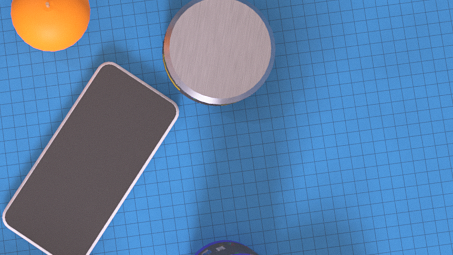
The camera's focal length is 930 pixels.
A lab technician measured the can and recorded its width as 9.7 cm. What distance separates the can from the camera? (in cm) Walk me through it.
Real span ~ 9.7 cm (given)
Edge pixels: (178, 90), (258, 10)
Span in pixels = sqrt((258 - 178)**2 + (90 - 10)**2) = 113 px
Distance from the camera = focal length * real span / span in pixels = 930 * 9.7 / 113 = 79.8 cm
